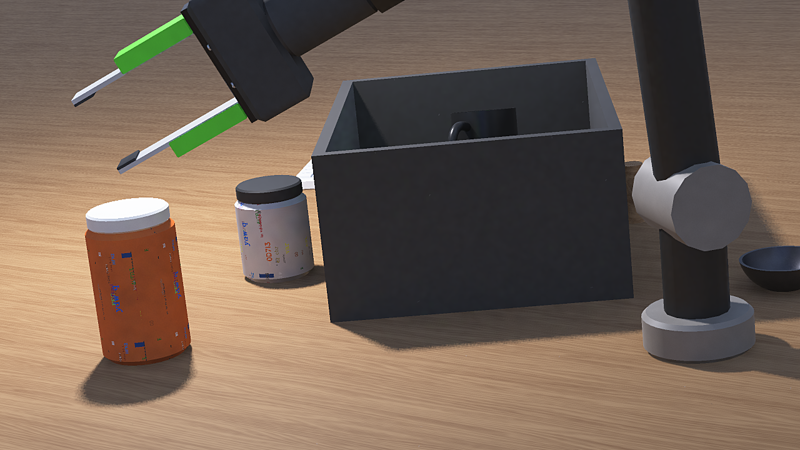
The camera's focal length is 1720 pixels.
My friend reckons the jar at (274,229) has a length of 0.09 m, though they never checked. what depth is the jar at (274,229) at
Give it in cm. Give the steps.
True size ≈ 11.8 cm
Opposite edges: (267, 175), (280, 281)
Size in the image = √((280 - 267)² + (281 - 175)²) = 107 px
Depth = focal length × true size / size in the image = 1720 × 11.8 / 107 = 189.7 cm
